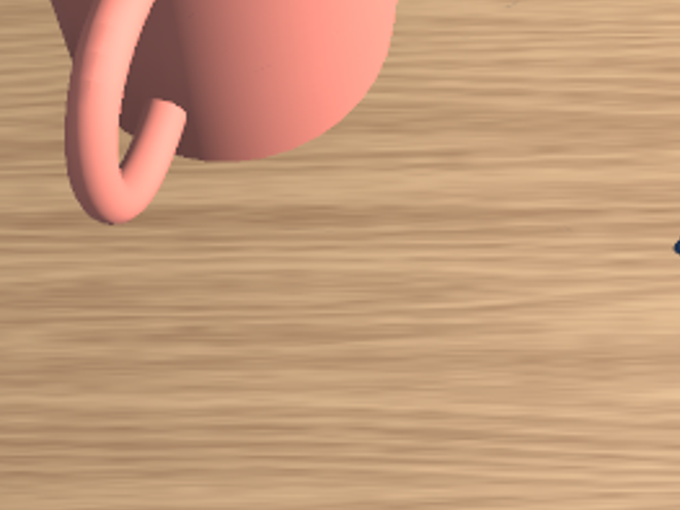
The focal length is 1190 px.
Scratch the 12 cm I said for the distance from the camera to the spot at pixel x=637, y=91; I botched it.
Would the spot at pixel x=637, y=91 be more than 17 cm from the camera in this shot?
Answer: yes
